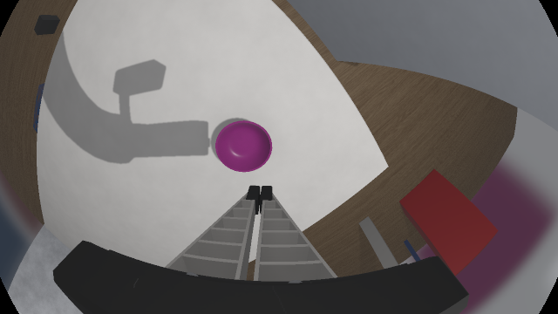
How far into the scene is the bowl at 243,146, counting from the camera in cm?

roughly 28.9 cm

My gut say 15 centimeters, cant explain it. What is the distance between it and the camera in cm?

roughly 28.9 cm

